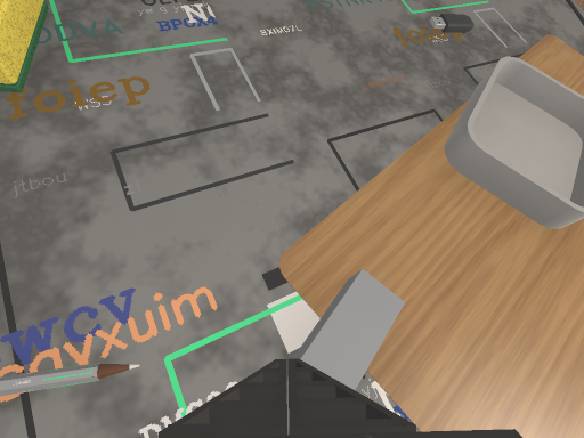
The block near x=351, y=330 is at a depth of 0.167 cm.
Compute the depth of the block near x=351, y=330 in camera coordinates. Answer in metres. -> Roughly 0.167 metres. The 0.167 cm figure must have the wrong number or unit.
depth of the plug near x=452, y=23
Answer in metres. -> 0.33 metres
